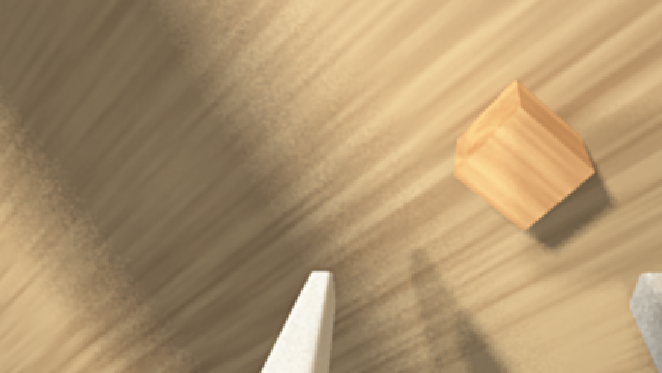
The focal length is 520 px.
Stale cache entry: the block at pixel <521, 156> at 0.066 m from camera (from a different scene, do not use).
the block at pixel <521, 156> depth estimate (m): 0.122
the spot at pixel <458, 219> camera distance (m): 0.16
